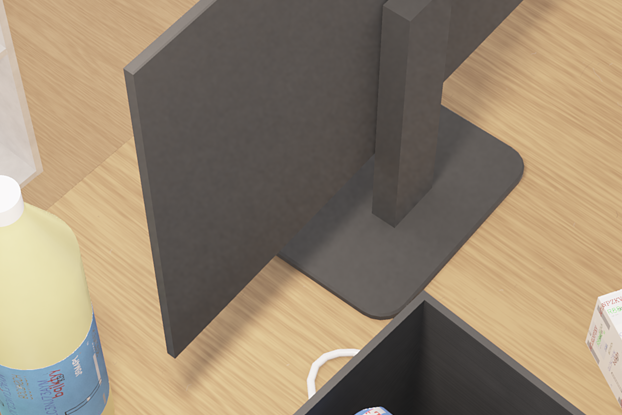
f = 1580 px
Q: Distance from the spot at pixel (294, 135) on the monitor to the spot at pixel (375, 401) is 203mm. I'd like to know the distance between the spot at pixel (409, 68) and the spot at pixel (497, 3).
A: Roughly 196mm.
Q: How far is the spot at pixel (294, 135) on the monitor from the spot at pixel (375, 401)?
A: 203mm.
